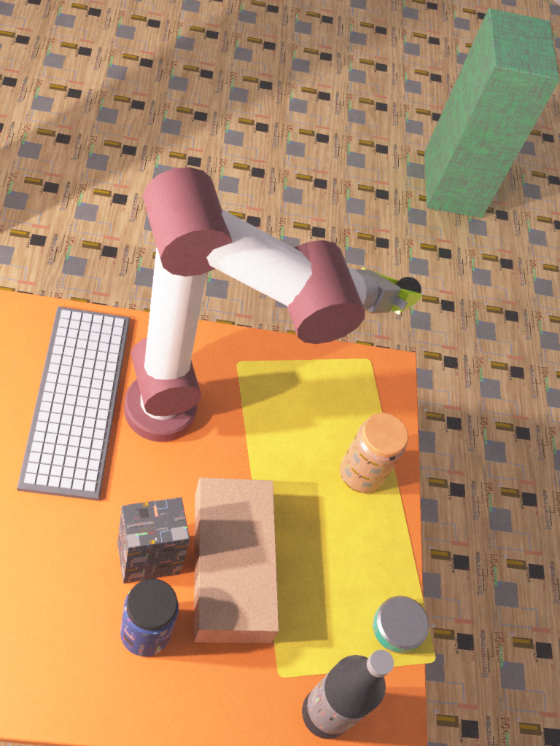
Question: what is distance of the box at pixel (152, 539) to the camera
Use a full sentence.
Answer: The range from the camera to the box at pixel (152, 539) is 1.33 m.

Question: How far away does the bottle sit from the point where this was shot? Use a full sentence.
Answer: The z-distance from the camera to the bottle is 1.22 m.

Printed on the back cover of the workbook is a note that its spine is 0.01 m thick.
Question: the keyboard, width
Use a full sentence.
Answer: The span of the keyboard from edge to edge is 0.13 m.

